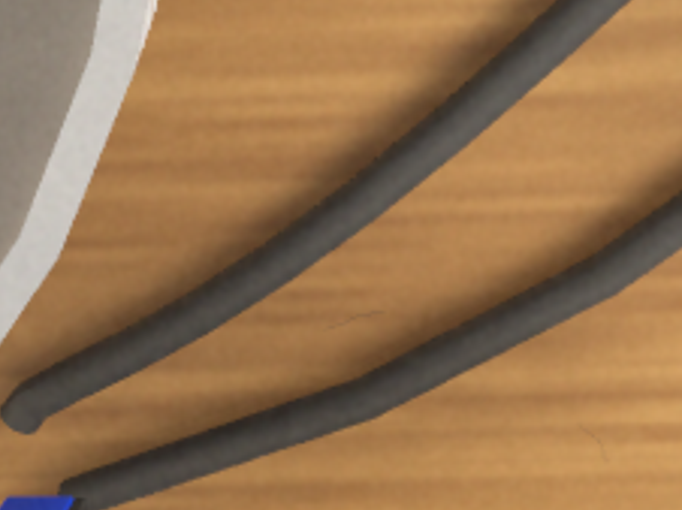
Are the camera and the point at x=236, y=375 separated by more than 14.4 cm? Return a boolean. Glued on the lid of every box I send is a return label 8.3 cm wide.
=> True
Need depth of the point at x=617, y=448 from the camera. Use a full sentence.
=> The point at x=617, y=448 is at a depth of 17.1 cm.
